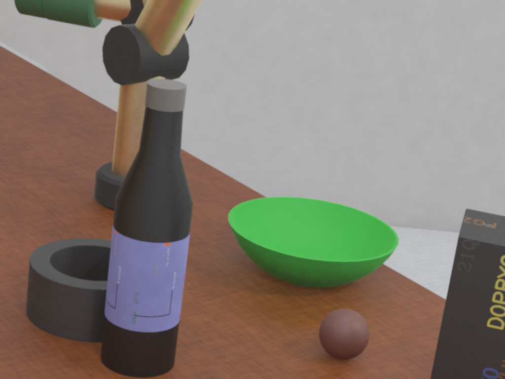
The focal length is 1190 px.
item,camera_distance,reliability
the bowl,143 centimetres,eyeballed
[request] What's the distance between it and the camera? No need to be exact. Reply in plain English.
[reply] Relative to the camera, the bowl sits at a depth of 123 centimetres.
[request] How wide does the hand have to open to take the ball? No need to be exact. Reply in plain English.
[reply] The physical width of the ball comes out to 4 centimetres.
